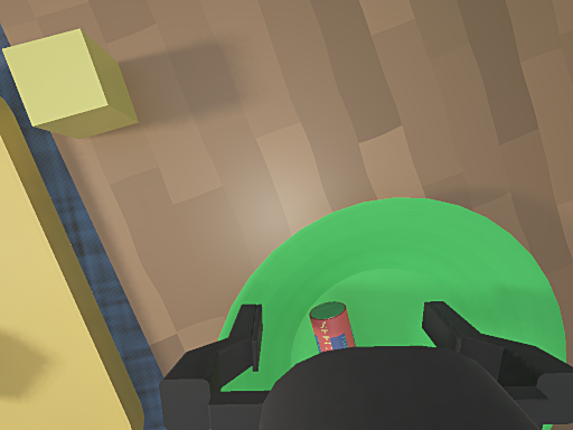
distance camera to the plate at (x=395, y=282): 17.5 centimetres
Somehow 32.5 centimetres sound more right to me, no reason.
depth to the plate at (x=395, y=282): 17.5 centimetres
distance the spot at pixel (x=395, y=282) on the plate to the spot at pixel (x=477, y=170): 8.5 centimetres
